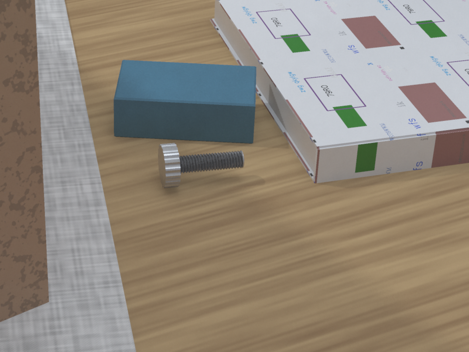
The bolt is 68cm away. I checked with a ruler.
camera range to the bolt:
68cm.
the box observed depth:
71cm.
